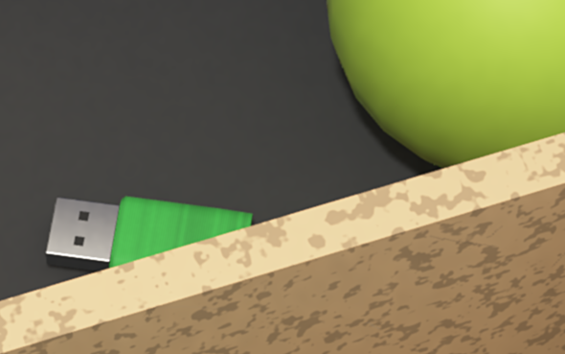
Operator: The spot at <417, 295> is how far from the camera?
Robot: 414 mm.
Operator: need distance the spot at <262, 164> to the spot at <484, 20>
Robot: 66 mm.
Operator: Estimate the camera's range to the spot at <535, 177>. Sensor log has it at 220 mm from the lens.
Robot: 220 mm.
